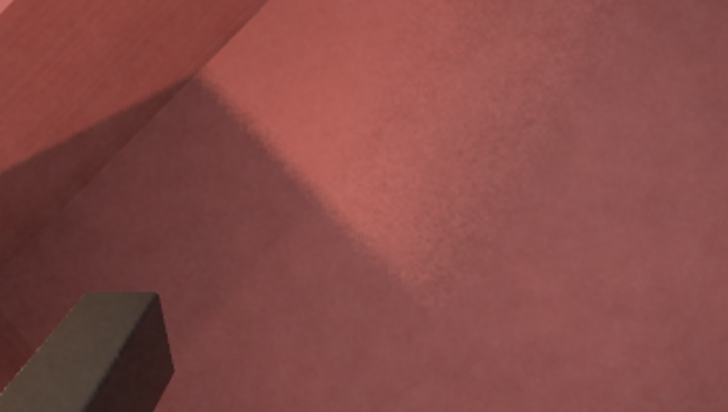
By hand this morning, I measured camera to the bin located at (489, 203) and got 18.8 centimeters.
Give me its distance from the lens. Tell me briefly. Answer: 18.8 centimeters.
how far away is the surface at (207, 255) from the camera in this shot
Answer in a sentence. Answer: That's 20.1 centimeters.
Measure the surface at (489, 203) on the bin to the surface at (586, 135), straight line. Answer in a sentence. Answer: I get 2.2 centimeters.
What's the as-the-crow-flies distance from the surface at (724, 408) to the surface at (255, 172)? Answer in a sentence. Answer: It comes to 9.8 centimeters.
